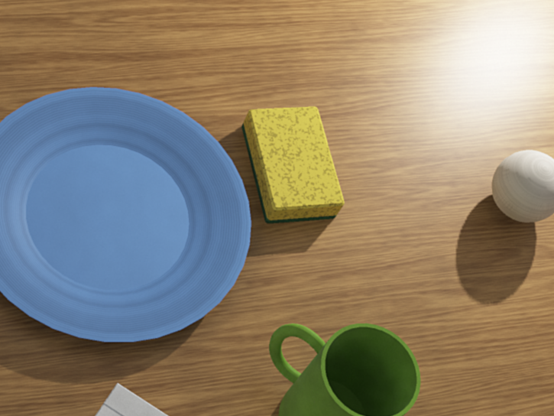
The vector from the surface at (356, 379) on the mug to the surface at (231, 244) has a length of 156 mm.
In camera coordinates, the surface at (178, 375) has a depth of 965 mm.
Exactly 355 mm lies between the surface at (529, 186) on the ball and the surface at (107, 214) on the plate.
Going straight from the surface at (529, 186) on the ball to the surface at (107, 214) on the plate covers 355 mm.
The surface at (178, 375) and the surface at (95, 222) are 140 mm apart.
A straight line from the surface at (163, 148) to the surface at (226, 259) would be 113 mm long.
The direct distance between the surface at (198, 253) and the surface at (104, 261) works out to 76 mm.
